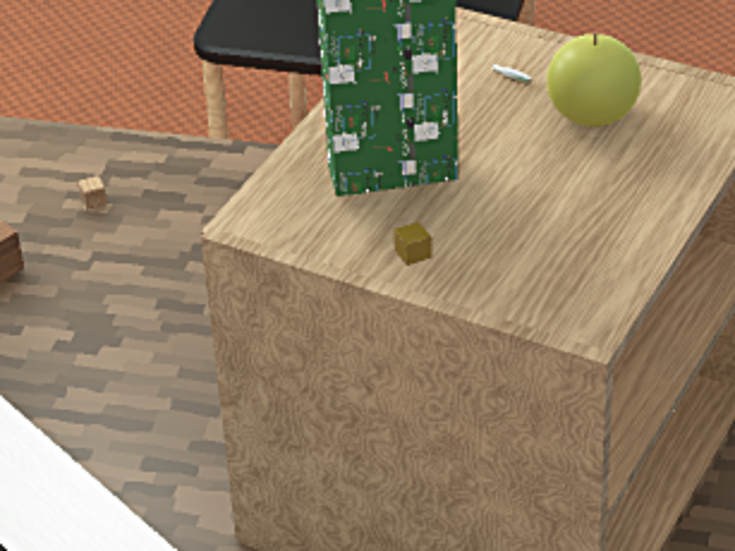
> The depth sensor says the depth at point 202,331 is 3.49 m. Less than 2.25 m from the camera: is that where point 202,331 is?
no
